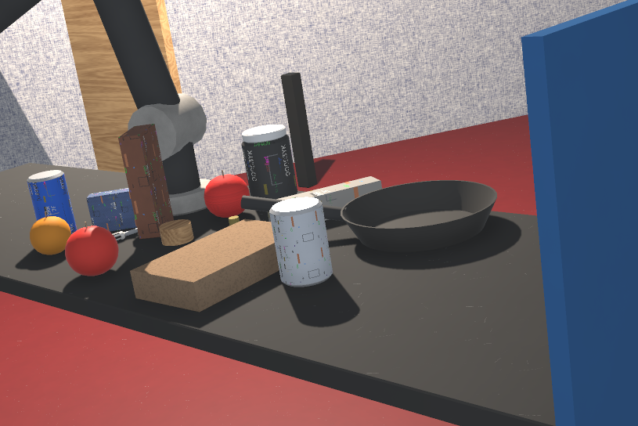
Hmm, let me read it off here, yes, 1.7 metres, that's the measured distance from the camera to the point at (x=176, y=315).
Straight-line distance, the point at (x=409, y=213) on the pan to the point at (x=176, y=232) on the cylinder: 0.5 metres.
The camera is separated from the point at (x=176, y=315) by 1.7 metres.
